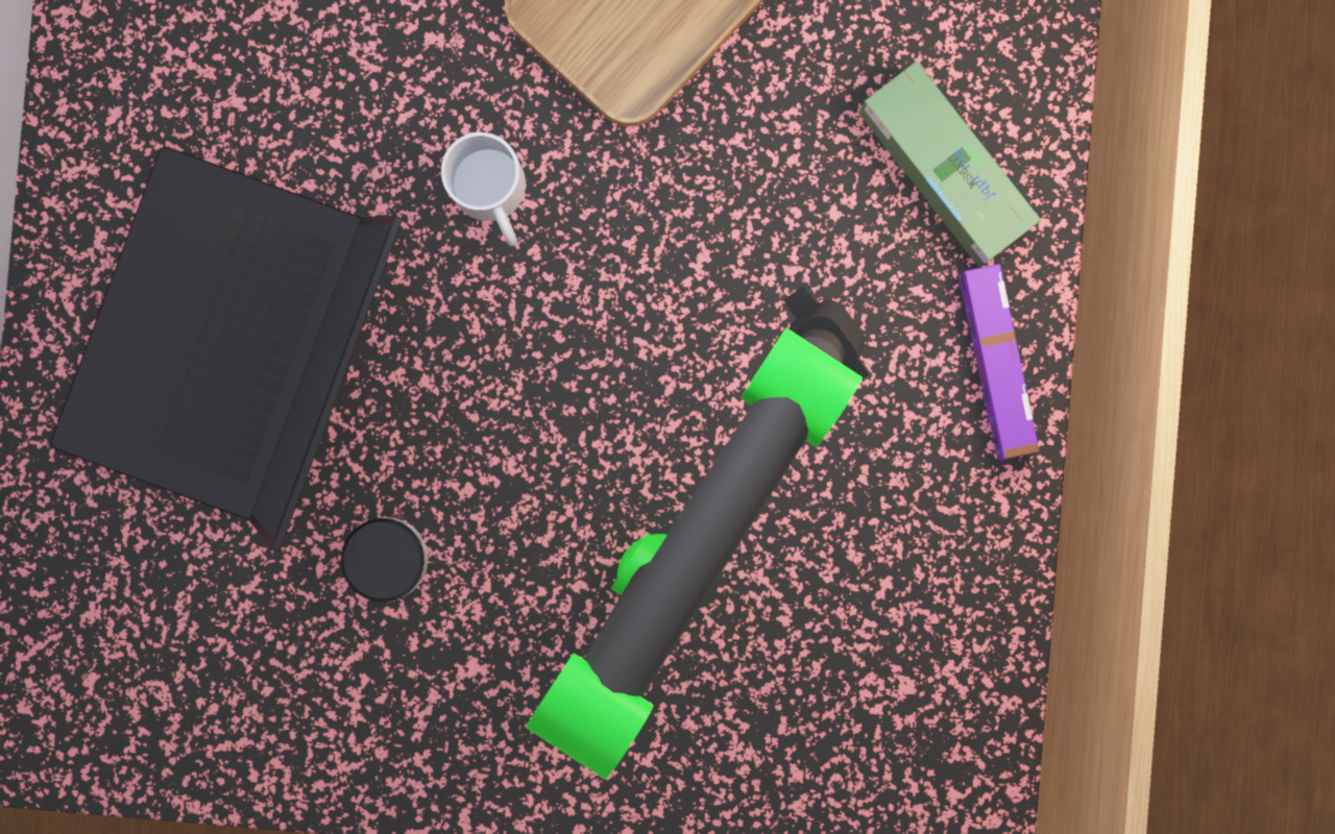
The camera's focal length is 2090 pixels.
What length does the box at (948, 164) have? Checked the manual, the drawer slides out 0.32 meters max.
Along its longest axis, the box at (948, 164) measures 0.2 meters.
